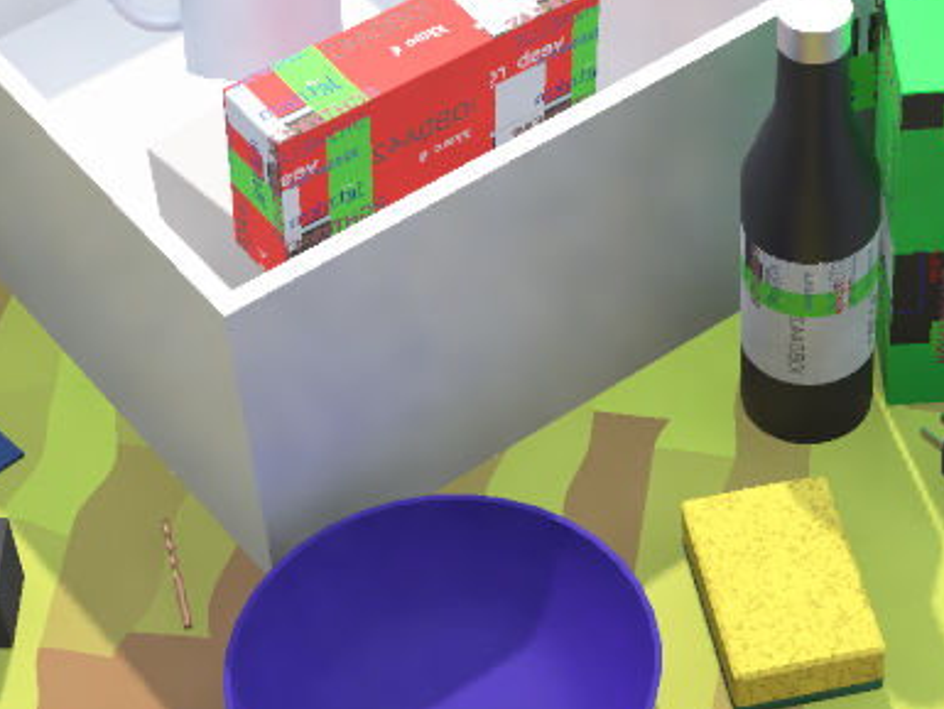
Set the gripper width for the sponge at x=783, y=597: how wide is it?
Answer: roughly 7 cm
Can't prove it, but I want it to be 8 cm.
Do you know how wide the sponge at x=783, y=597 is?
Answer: roughly 7 cm
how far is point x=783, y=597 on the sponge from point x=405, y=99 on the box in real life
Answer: roughly 26 cm
